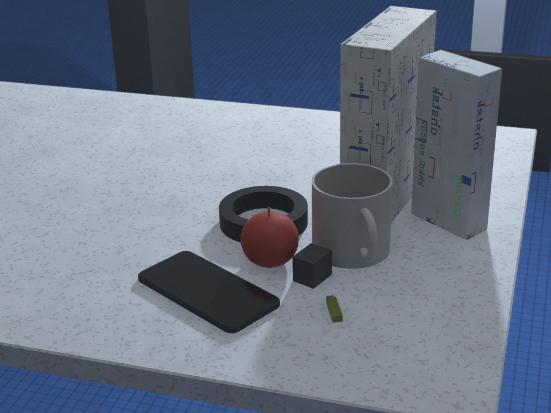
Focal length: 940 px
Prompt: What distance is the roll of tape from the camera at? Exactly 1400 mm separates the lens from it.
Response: 1400 mm.

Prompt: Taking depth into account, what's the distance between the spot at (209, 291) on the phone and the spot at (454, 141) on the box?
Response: Around 385 mm.

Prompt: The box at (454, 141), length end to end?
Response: Around 245 mm.

